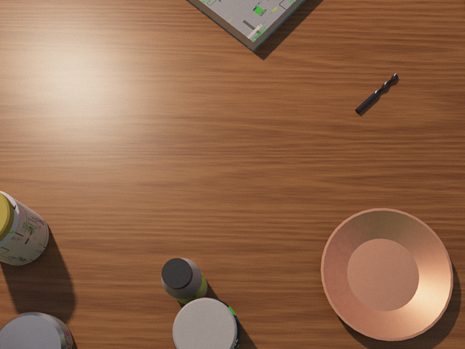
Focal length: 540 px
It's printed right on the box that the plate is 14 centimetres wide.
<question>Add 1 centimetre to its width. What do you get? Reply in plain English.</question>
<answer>Going by the figure you gave, it's 15 centimetres.</answer>
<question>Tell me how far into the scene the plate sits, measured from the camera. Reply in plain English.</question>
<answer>The distance from the camera to the plate is 59.5 centimetres.</answer>
